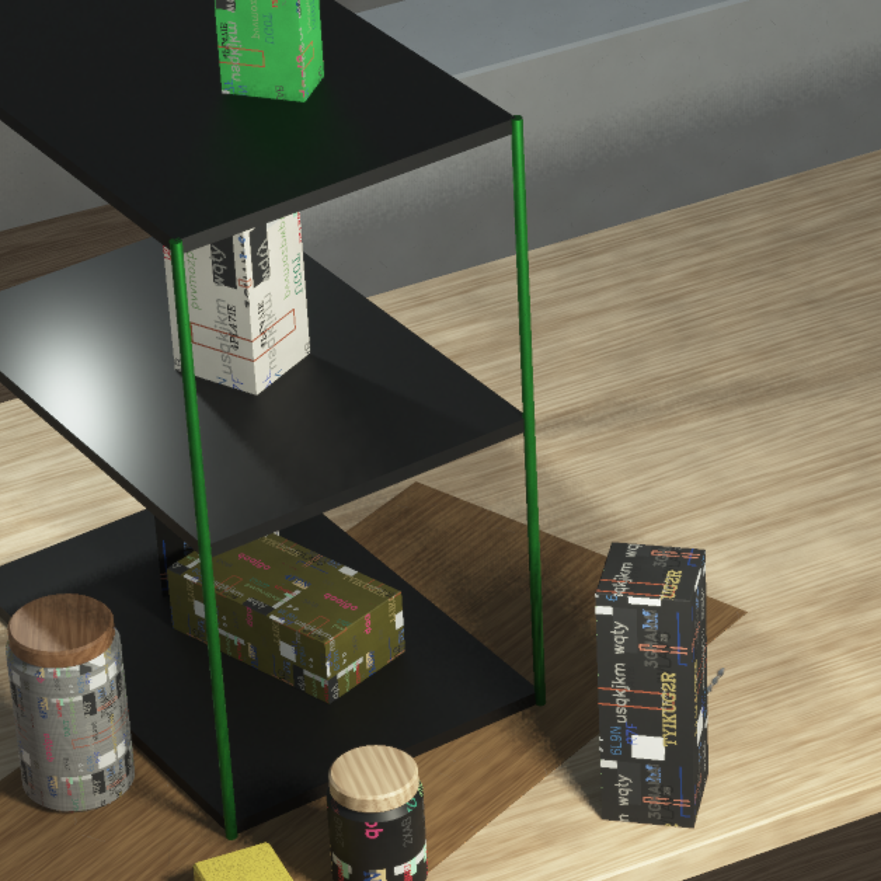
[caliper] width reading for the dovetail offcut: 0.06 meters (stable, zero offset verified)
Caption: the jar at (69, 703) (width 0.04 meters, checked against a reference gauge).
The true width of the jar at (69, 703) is 0.04 meters.
